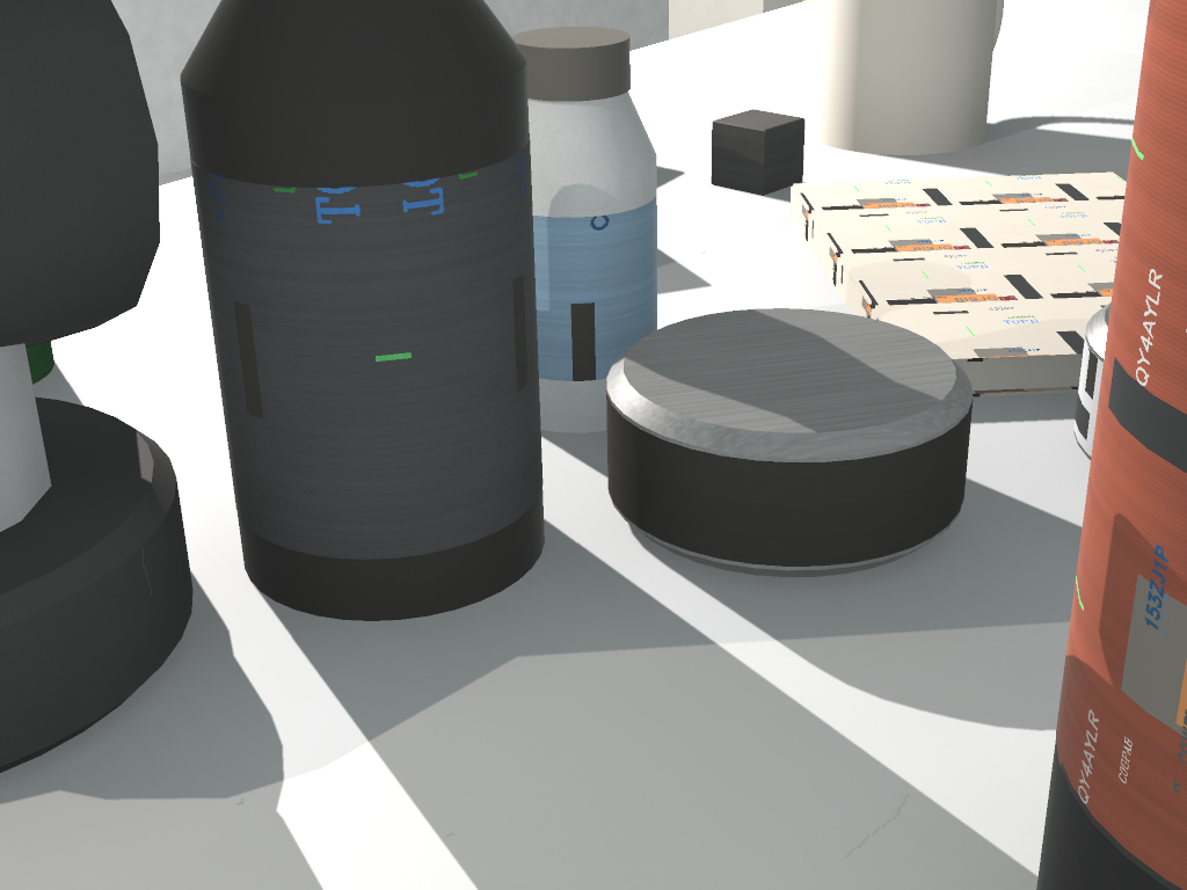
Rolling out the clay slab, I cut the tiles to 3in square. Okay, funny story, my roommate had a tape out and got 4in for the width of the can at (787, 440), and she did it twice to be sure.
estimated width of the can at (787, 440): 4in.
